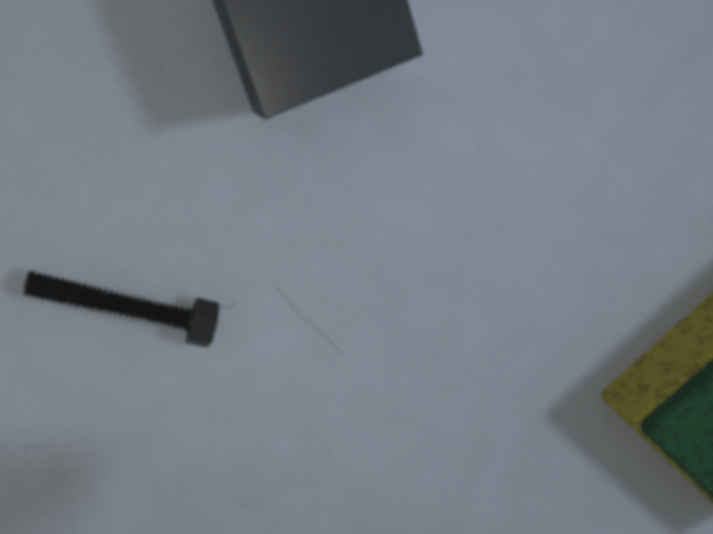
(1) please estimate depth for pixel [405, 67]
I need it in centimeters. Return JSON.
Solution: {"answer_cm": 20.7}
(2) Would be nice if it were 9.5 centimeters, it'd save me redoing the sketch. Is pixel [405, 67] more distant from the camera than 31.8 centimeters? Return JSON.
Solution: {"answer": false}
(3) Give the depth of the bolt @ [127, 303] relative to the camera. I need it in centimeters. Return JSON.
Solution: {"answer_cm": 19.7}
